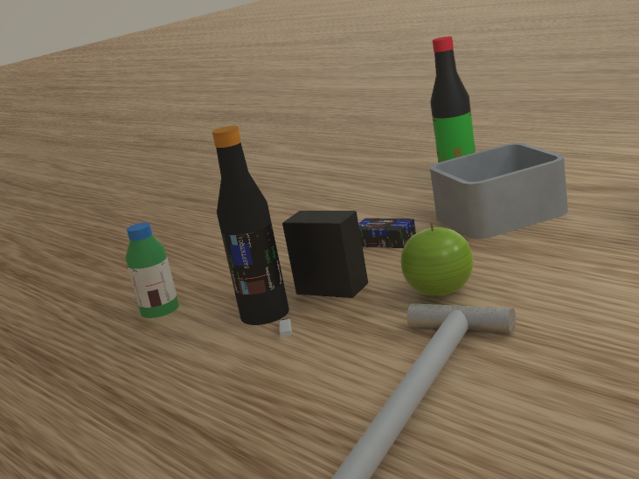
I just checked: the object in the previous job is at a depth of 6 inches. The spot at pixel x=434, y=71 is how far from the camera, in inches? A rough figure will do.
approx. 93 inches

